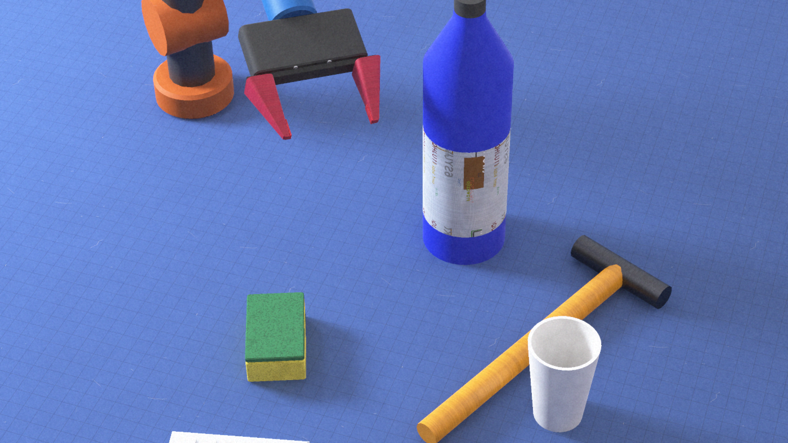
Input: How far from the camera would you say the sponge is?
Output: It's 1.49 meters away.
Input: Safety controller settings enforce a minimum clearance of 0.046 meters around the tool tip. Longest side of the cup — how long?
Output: close to 0.11 meters
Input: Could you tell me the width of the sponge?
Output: roughly 0.06 meters
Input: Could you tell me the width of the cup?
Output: That'd be about 0.06 meters.
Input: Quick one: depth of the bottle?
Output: Close to 1.49 meters.
